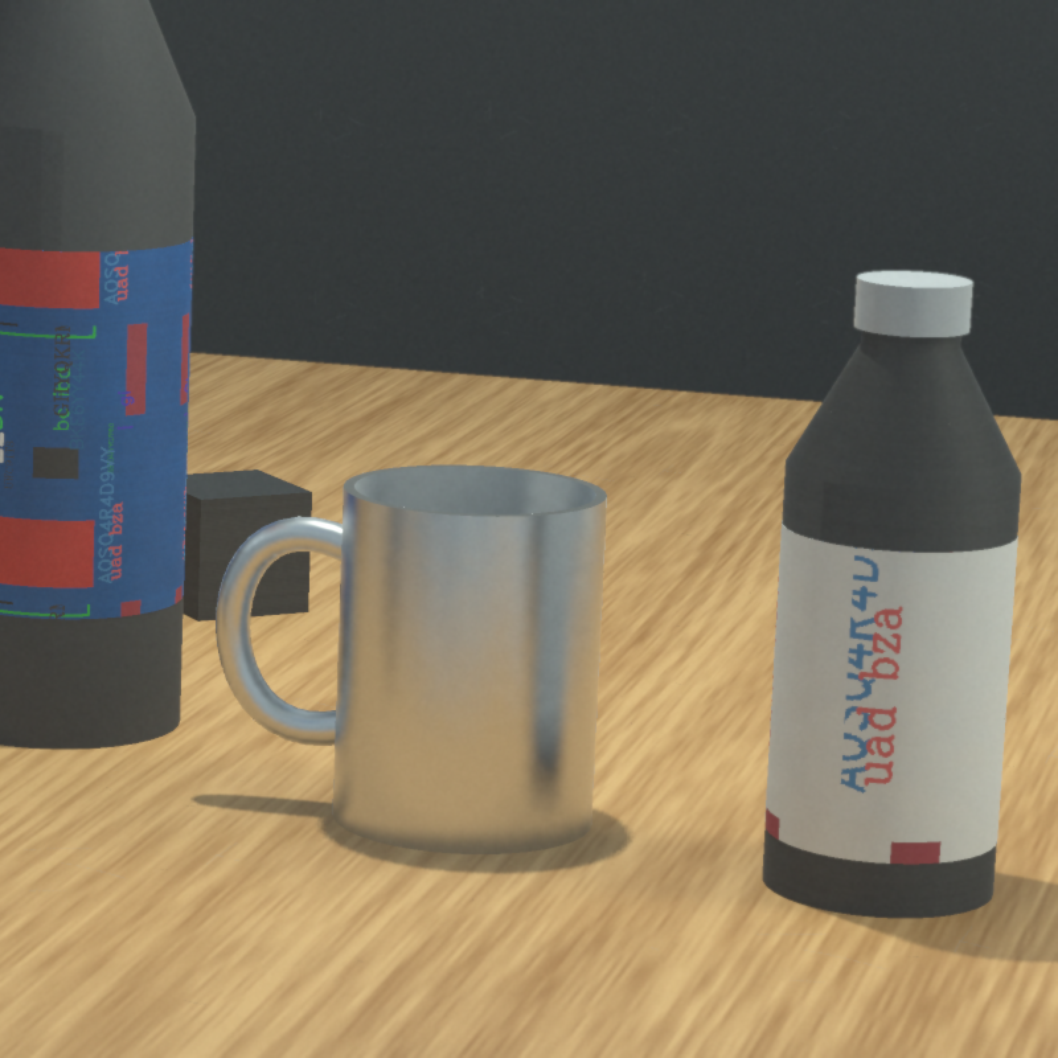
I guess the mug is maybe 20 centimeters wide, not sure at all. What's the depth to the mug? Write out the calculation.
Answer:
Real span ≈ 11.0 cm
Opposite edges: (217, 647), (598, 665)
Apparent span = √((598 − 217)² + (665 − 647)²) = 381 px
Focal length ≈ 4140 px
Distance from the camera = focal length × real span / apparent span = 4140 × 11.0 / 381 = 119.5 cm
